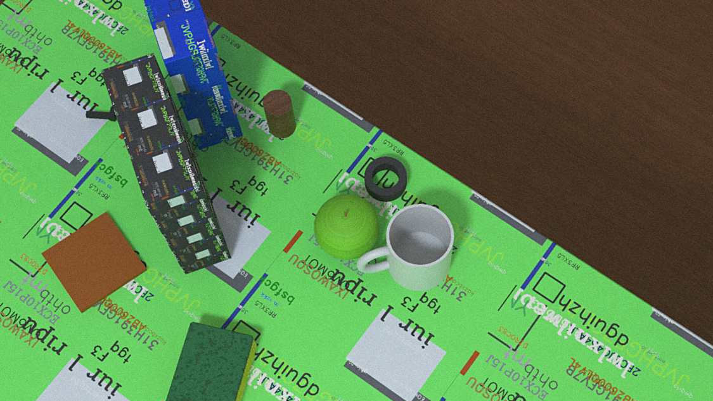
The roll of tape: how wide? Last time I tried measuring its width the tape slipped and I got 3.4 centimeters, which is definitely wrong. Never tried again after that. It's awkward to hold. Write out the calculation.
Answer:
Distance ~ 130.4 cm
Endpoints: (364, 179), (406, 179)
Size in the image = 406 - 364 = 42 px
Focal length ~ 1110 px
Actual size = distance * size in the image / focal length = 130.4 * 42 / 1110 = 4.9 cm
